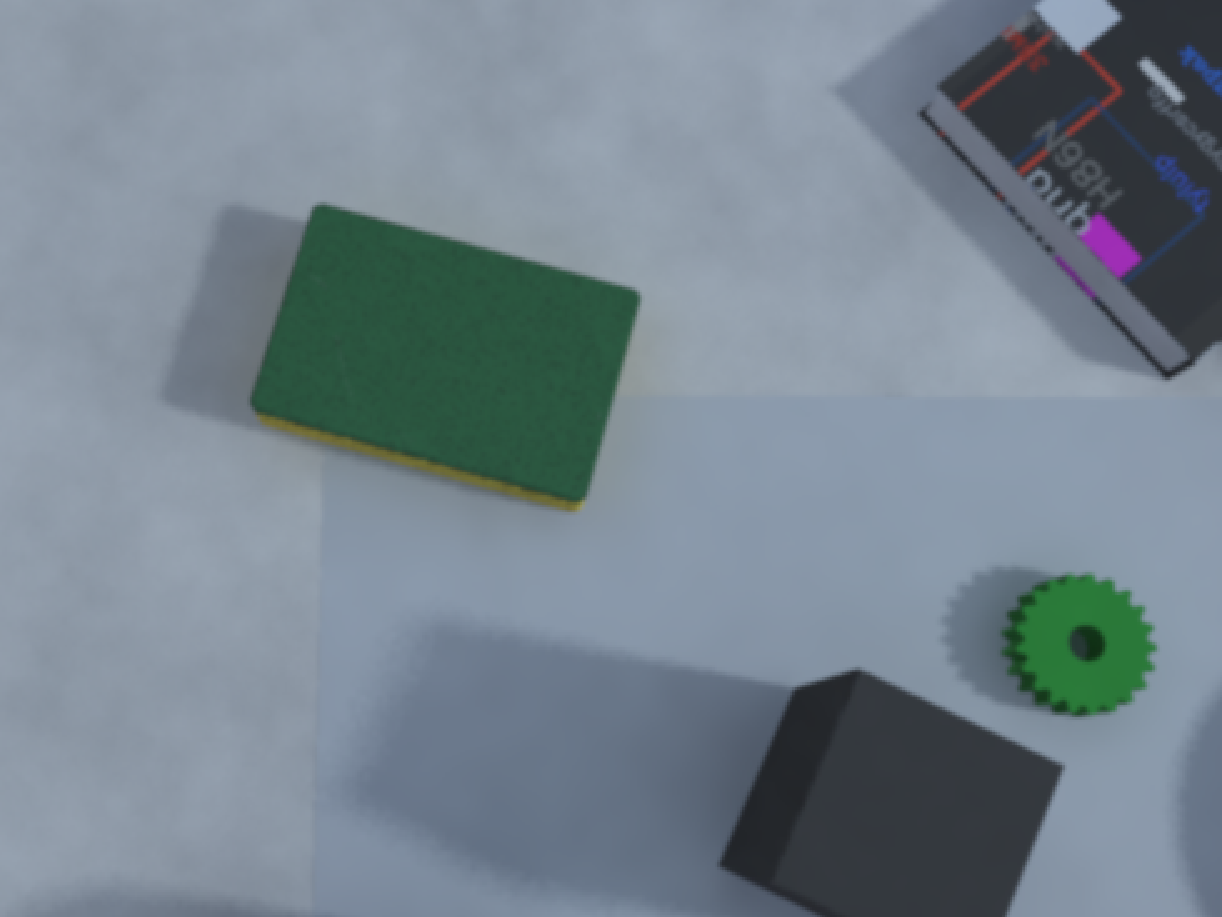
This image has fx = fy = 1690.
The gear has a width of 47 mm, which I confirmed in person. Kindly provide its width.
47 mm

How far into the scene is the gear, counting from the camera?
537 mm

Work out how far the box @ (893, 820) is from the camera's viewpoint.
448 mm

